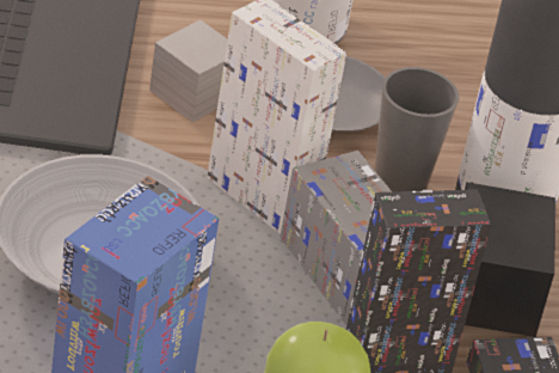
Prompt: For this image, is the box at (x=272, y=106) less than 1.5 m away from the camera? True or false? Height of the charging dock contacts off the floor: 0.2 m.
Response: False

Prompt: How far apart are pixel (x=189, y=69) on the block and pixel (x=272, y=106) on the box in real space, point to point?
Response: I get 0.16 m.

